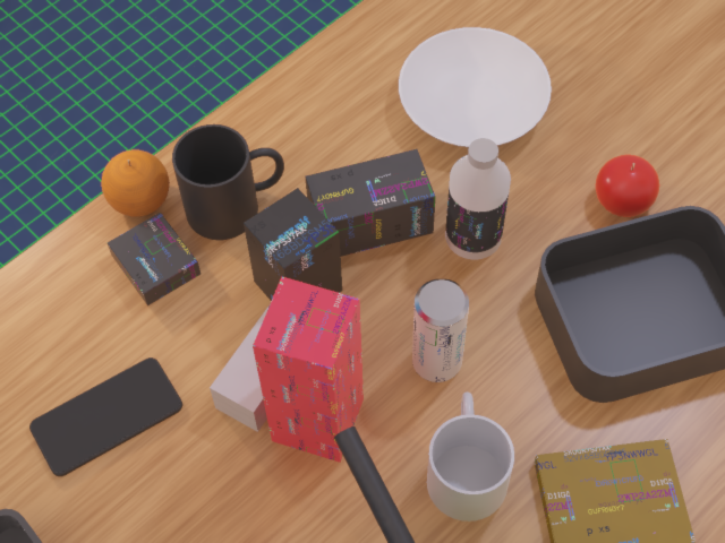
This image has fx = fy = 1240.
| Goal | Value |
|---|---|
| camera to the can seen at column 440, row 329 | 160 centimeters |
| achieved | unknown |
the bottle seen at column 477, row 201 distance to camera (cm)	127.8
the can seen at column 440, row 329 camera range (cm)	119.3
